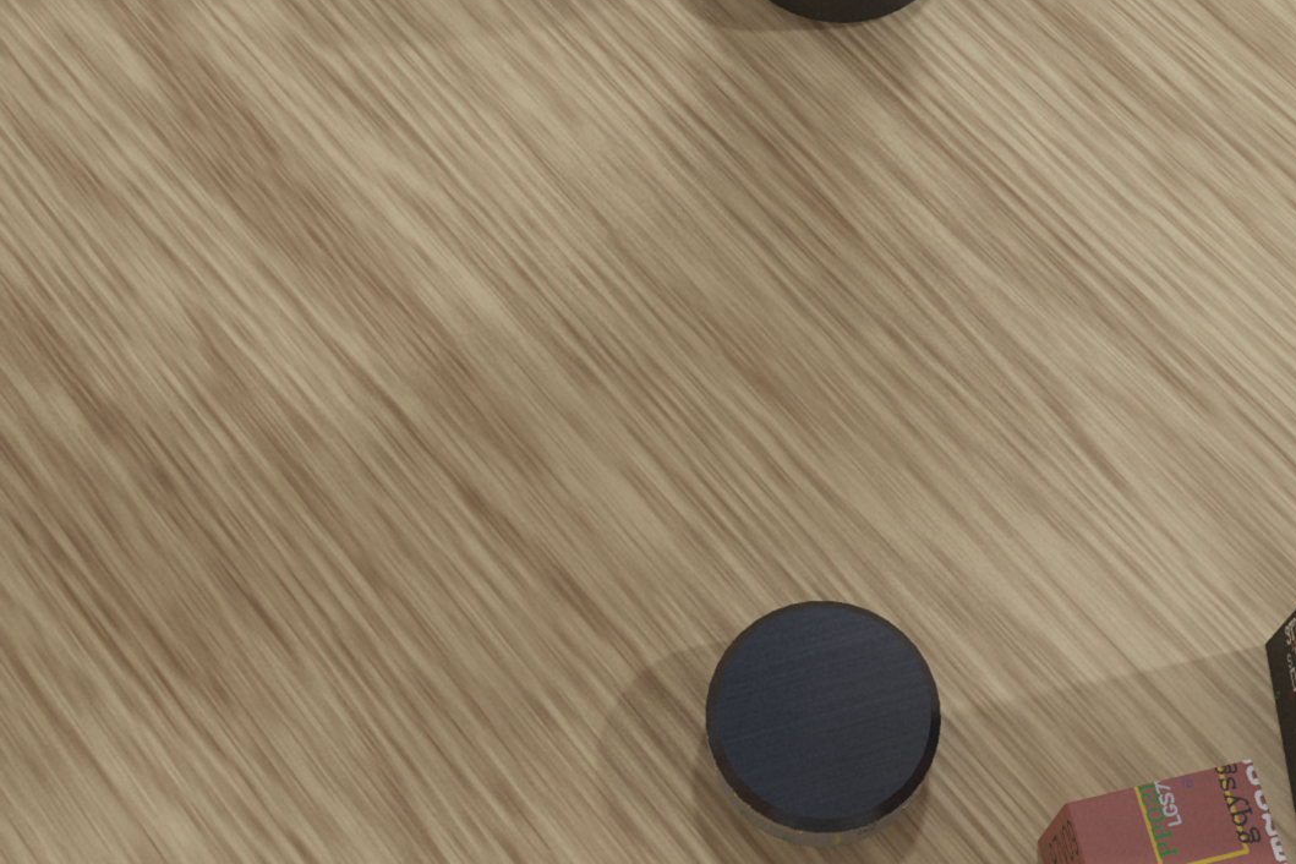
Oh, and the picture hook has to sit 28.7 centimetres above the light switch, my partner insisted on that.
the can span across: 8.4 centimetres
